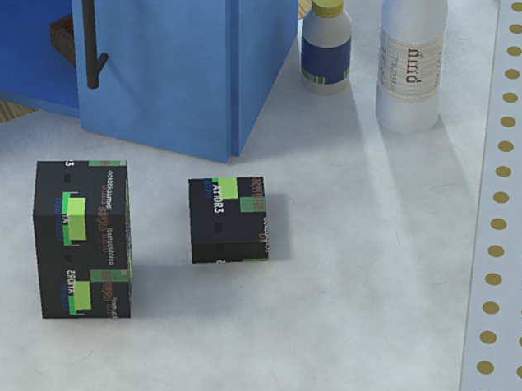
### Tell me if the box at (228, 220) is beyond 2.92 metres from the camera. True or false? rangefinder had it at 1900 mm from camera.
false

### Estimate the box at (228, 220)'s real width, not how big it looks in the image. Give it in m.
0.07 metres

